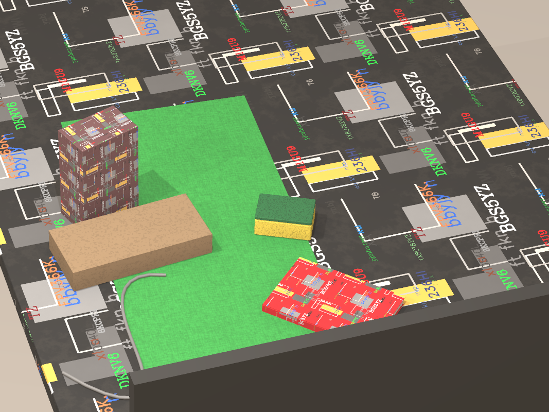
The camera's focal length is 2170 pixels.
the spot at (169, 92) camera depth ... 3.5 m
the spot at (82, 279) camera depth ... 3.13 m
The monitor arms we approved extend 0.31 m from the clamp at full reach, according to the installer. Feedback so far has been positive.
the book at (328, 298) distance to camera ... 3.13 m
